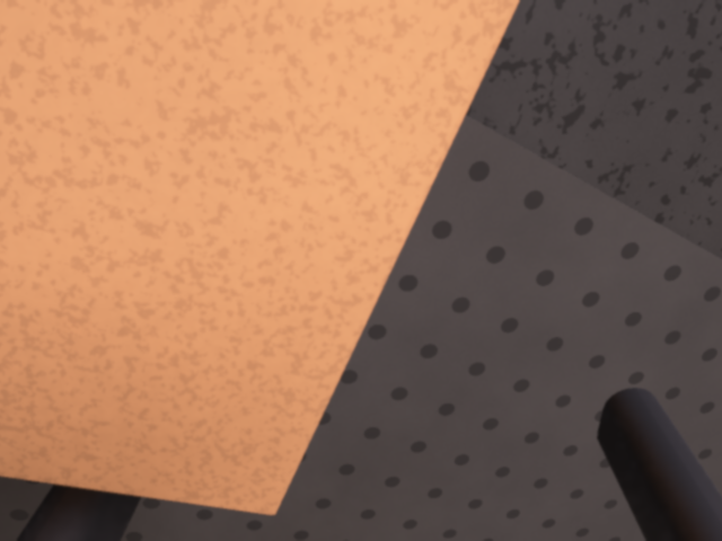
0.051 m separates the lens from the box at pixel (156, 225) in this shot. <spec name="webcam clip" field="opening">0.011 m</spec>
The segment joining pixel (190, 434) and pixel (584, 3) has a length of 0.133 m.
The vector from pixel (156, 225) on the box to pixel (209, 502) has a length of 0.038 m.
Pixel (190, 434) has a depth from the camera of 0.064 m.
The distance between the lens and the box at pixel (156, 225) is 0.051 m.
